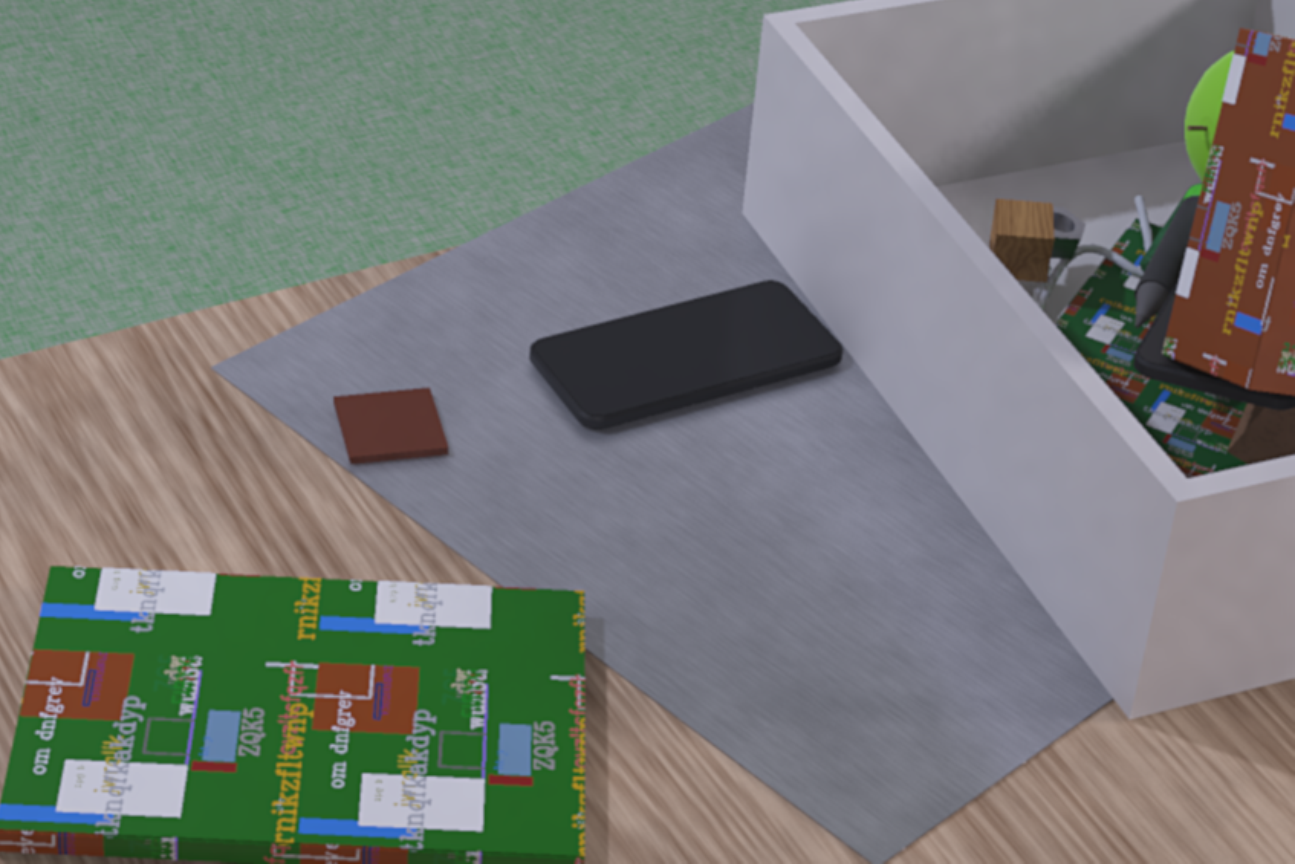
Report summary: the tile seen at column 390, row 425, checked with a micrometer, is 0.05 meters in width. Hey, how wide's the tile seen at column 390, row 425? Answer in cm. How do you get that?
Real size ≈ 5.0 cm (as stated)
Answer: 5.0 cm
